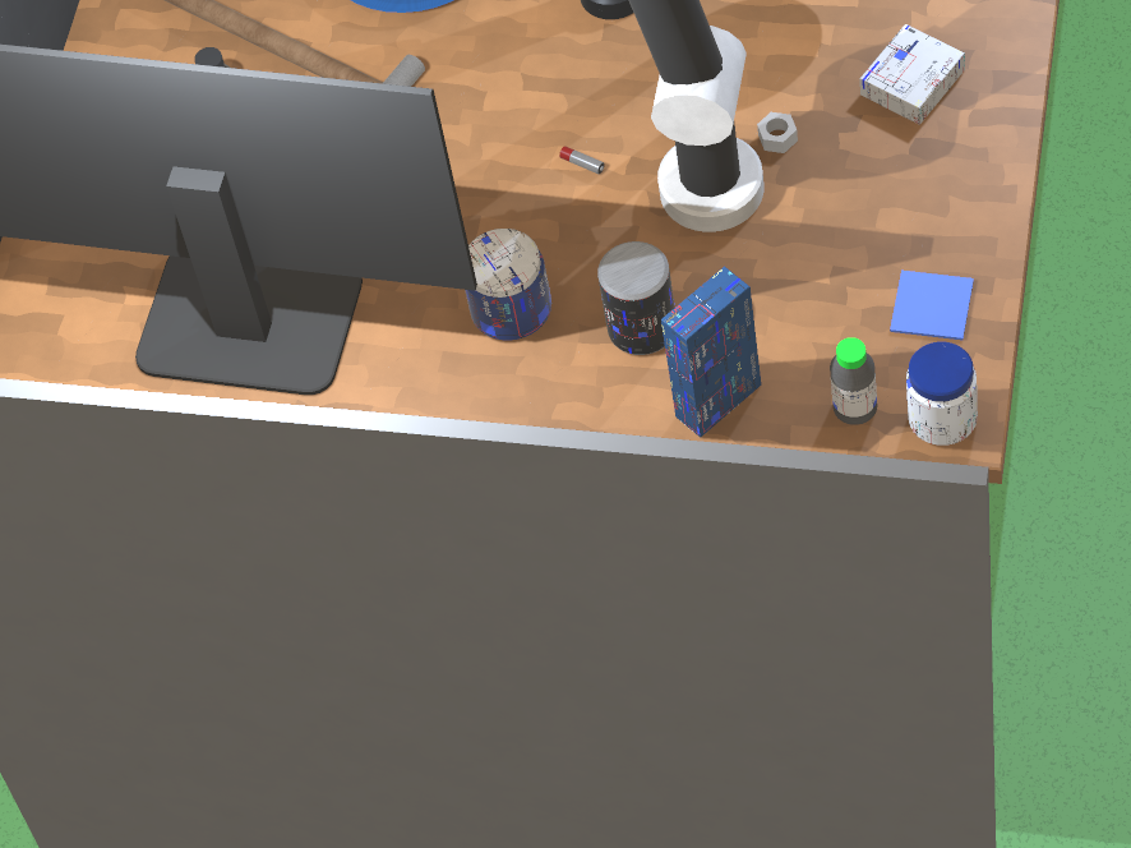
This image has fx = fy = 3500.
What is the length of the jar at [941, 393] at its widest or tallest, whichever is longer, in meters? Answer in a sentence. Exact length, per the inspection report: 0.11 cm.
That 0.11 cm doesn't fit this picture. I'd estimate 0.11 m.

